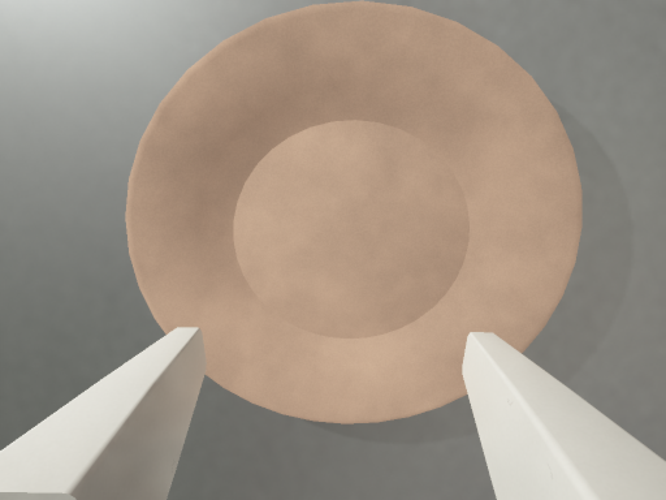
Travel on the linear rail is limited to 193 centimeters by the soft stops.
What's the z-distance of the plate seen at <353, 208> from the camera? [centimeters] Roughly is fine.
22
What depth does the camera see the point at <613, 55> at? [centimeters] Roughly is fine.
19
